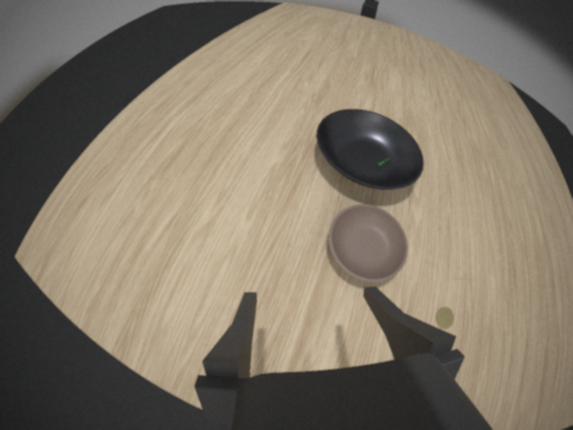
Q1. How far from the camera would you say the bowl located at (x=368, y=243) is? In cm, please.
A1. about 25.3 cm

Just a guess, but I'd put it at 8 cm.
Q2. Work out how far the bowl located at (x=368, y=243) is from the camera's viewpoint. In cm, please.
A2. about 25.3 cm

